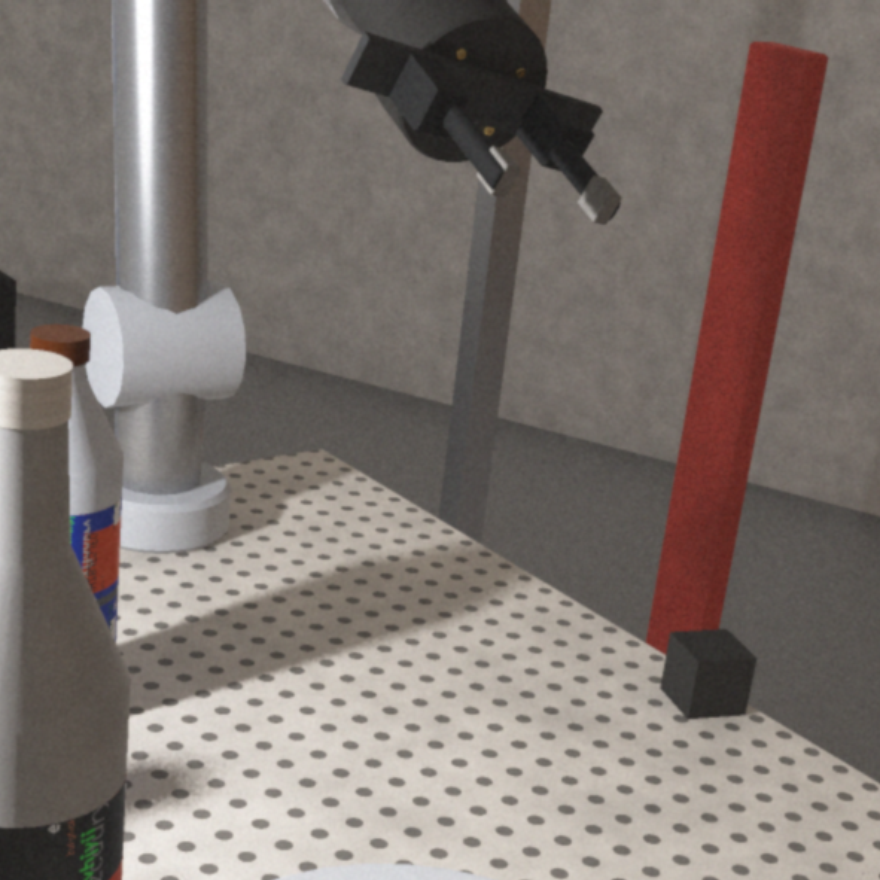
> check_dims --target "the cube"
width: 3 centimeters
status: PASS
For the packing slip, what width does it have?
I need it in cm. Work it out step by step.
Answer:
Actual span ≈ 3.0 cm (given)
Answer: 3.0 cm
